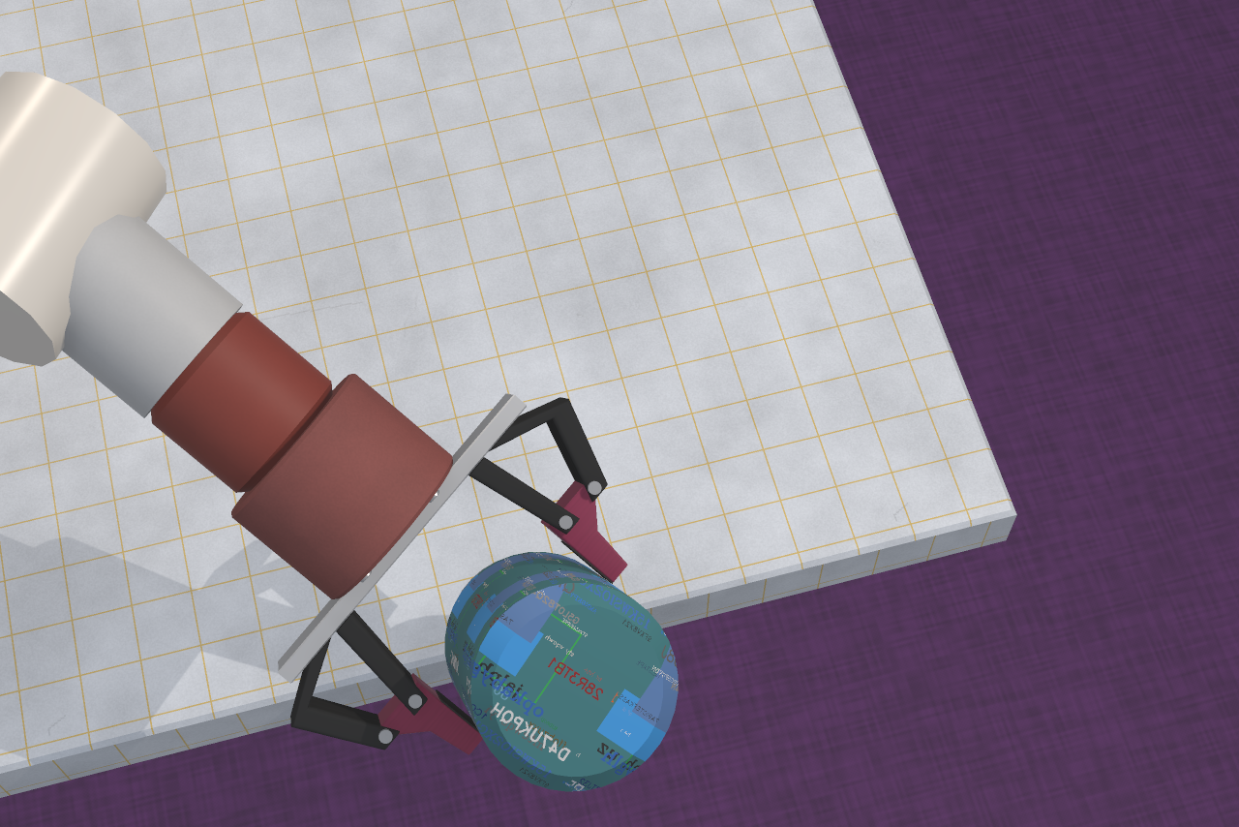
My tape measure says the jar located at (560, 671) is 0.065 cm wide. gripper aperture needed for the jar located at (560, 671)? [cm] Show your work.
0.065 cm can't be right, so I'll go by the picture.
Distance ≈ 60.6 cm
Edges: (471, 718), (652, 617)
Size in pixels = sqrt((652 - 471)^2 + (718 - 617)^2) = 207 px
Focal length ≈ 1940 px
Actual size = distance * size in pixels / focal length = 60.6 * 207 / 1940 = 6.5 cm
